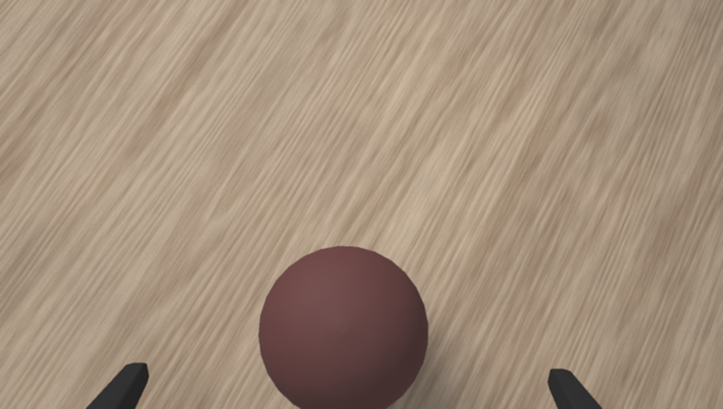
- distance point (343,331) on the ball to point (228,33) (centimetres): 15.1
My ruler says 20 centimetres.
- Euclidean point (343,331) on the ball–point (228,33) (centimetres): 20
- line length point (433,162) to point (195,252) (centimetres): 13.8
